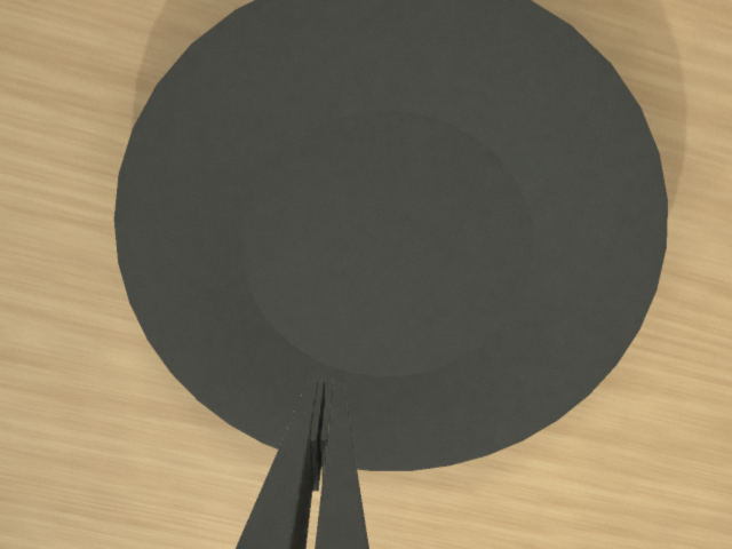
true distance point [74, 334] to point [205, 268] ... 8.2 cm
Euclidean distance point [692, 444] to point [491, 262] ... 15.2 cm
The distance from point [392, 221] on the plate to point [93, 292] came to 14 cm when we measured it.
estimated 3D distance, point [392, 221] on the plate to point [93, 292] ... 14 cm
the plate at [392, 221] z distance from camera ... 21.7 cm
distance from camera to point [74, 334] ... 25.2 cm
